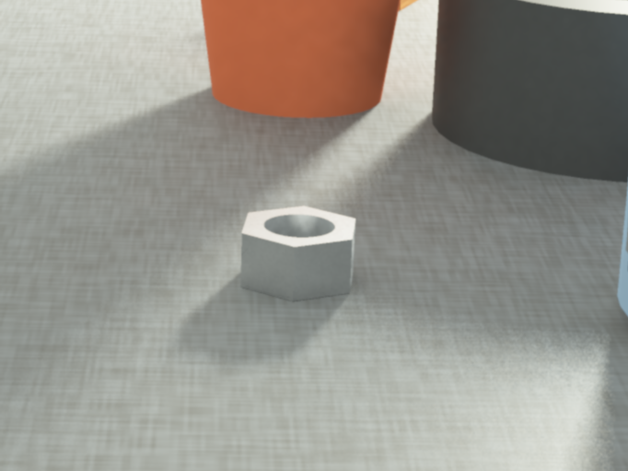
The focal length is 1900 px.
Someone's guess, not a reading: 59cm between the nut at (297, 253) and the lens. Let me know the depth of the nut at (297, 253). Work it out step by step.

Real size ≈ 2.6 cm
Edges: (241, 252), (352, 255)
Apparent size = √((352 - 241)² + (255 - 252)²) = 111 px
Depth = focal length · real size / apparent size = 1900 · 2.6 / 111 = 44.5 cm
